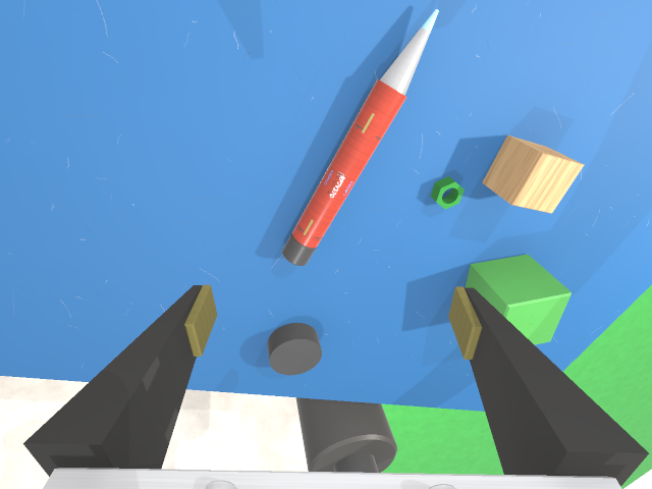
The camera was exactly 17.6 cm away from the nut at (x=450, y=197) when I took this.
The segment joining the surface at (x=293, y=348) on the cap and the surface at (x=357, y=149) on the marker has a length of 11 cm.
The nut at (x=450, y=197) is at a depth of 17.6 cm.
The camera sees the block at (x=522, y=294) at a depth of 18.4 cm.
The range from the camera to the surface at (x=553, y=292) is 18.4 cm.
